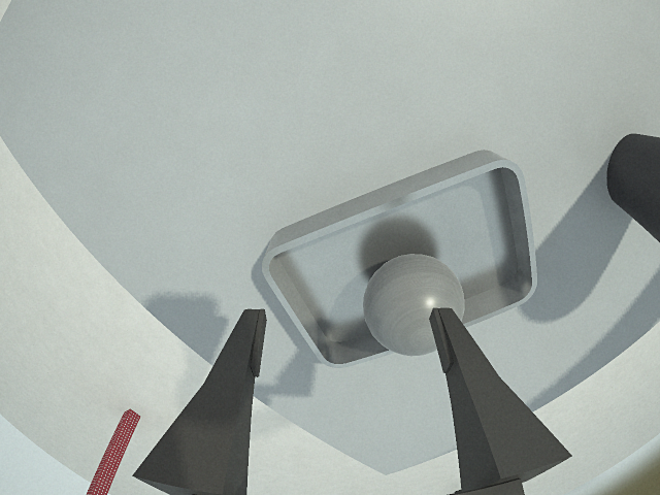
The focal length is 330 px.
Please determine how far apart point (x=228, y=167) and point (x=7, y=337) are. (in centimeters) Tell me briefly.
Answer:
approx 231.1 centimeters
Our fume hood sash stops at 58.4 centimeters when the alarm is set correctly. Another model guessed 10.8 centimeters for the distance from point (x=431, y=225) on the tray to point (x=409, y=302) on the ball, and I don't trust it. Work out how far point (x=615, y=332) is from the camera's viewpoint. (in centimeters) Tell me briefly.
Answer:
Close to 24.3 centimeters.
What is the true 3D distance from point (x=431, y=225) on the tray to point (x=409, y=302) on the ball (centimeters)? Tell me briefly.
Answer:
Looks like 5.8 centimeters.
